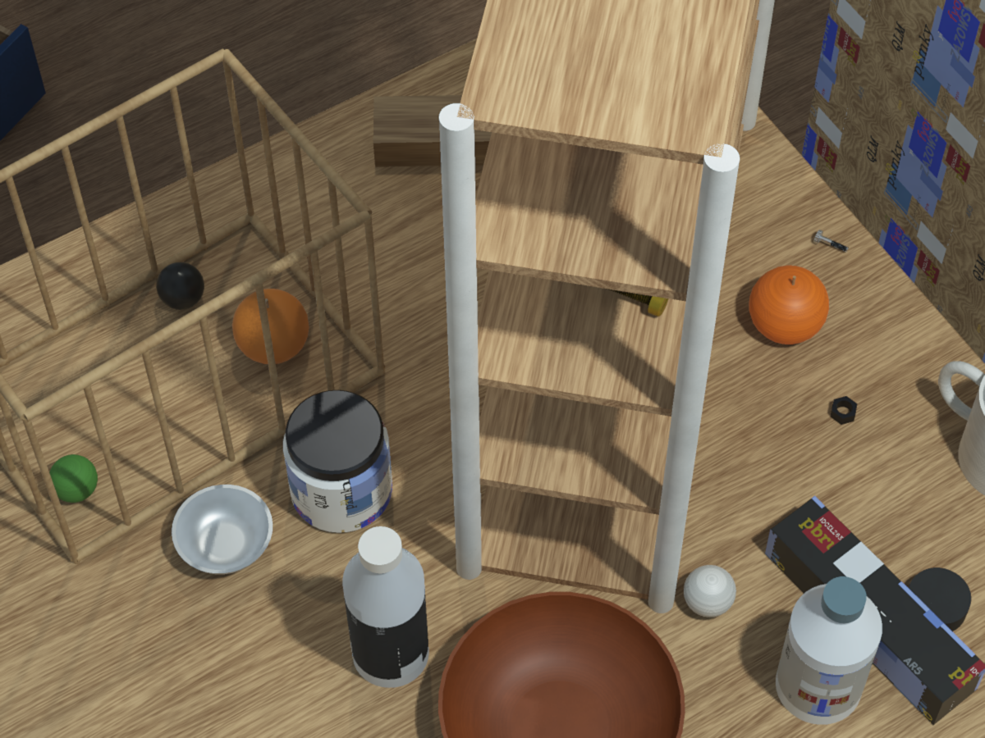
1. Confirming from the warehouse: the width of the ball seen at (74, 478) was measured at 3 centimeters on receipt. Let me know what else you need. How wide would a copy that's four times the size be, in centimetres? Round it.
12
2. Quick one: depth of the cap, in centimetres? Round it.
148
